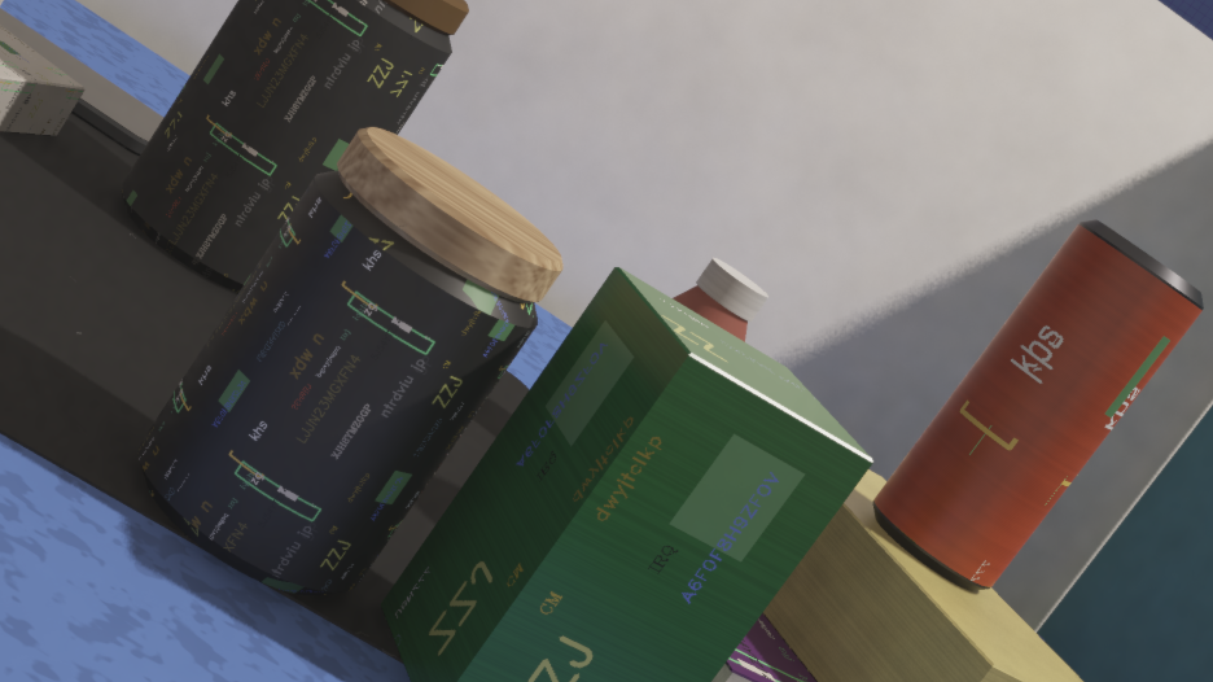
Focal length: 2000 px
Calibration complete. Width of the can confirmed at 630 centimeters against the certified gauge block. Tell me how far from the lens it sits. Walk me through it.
630 centimeters can't be right, so I'll go by the picture.
Physical size: about 5.2 cm
Edge pixels: (974, 363), (1094, 452)
Size in pixels = sqrt((1094 - 974)^2 + (452 - 363)^2) = 149 px
Distance = focal length * physical size / size in pixels = 2000 * 5.2 / 149 = 69.8 cm
